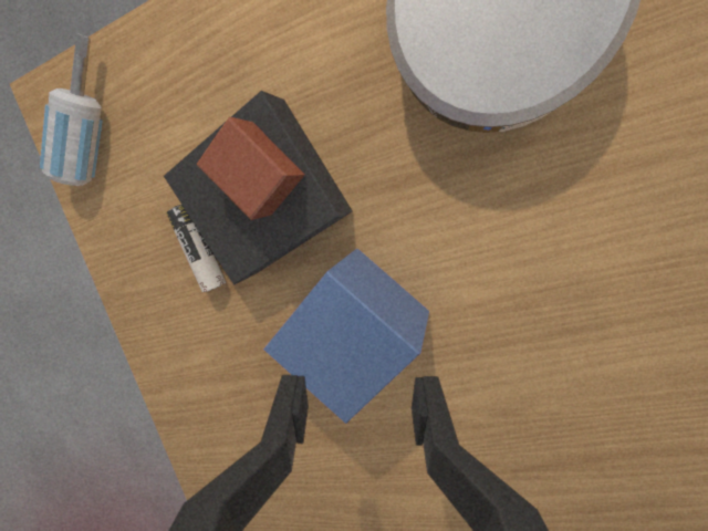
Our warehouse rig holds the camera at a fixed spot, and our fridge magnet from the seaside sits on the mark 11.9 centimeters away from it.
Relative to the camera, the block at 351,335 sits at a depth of 15.9 centimeters.
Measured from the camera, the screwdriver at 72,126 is 20.7 centimeters away.
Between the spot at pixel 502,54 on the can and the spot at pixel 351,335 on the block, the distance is 12 centimeters.
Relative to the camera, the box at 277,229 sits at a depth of 18.4 centimeters.
